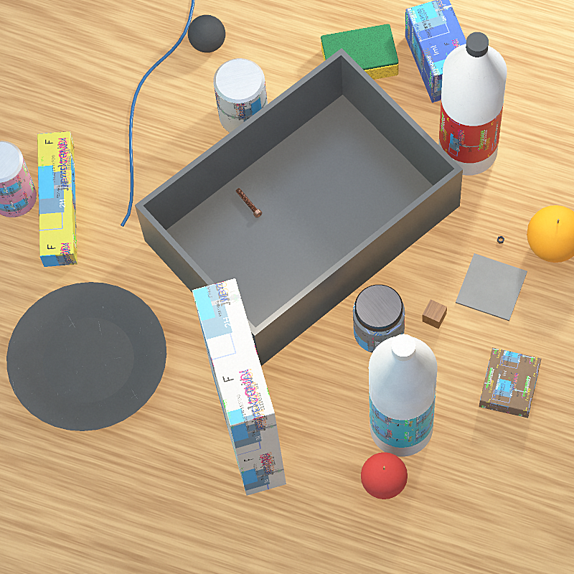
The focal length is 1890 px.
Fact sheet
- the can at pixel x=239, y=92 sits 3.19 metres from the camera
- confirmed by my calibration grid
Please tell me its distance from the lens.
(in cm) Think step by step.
Depth = 319.0 cm, as given
So the depth is 319.0 cm.
